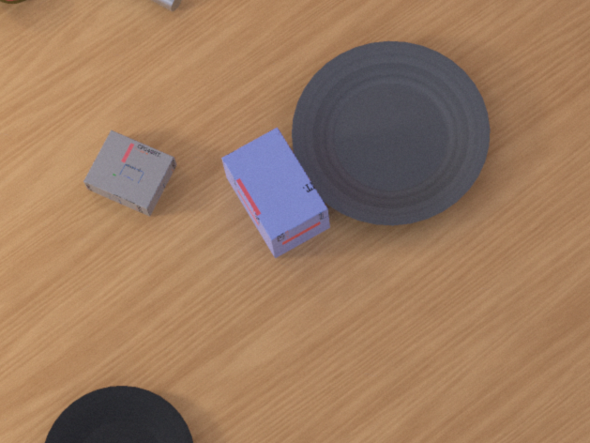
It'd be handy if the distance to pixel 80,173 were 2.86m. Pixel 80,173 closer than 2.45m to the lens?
Yes.

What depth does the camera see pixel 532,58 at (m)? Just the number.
2.14

